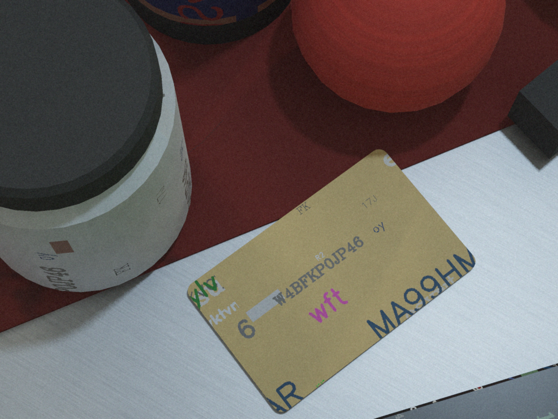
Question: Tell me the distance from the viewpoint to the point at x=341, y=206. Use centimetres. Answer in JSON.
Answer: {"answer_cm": 40.6}

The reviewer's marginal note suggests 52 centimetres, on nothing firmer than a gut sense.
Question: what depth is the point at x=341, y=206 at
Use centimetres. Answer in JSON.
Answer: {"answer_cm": 40.6}

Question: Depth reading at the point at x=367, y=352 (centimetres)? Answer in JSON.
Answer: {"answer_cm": 39.2}

